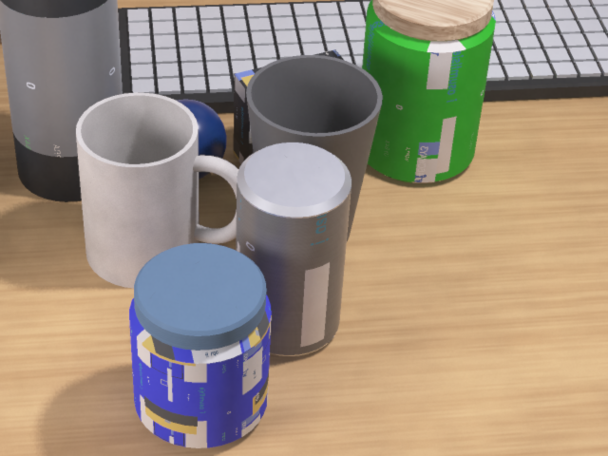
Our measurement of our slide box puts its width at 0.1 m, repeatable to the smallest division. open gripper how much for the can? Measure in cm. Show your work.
Distance ≈ 81.5 cm
Endpoints: (235, 248), (345, 250)
Size in pixels = √((345 - 235)² + (250 - 248)²) = 110 px
Focal length ≈ 1390 px
Real size = distance × size in pixels / focal length = 81.5 × 110 / 1390 = 6.4 cm
